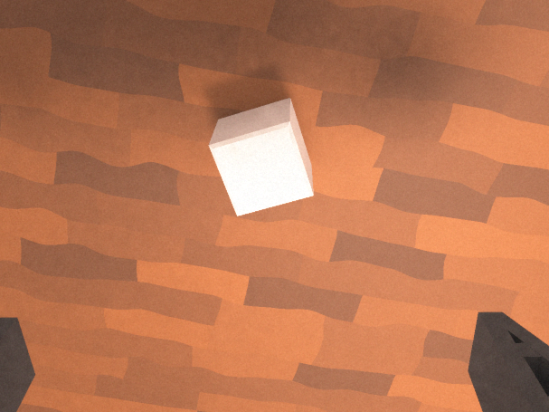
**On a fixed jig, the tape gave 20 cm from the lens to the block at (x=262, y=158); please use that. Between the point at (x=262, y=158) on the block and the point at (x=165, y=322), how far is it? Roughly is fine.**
I get 12 cm.

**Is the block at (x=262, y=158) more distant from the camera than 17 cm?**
Yes

